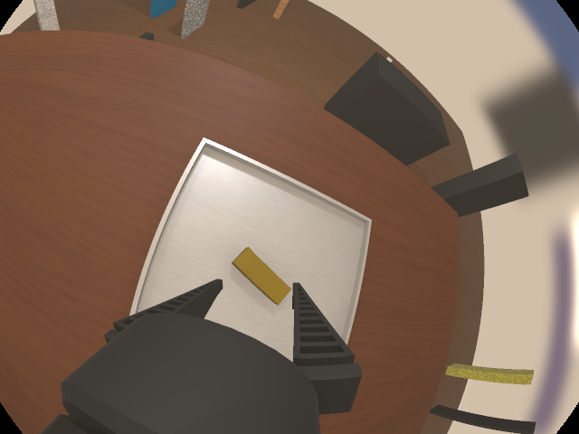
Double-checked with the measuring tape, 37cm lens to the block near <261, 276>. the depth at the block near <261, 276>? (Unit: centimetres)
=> No need to estimate: it's 37cm.
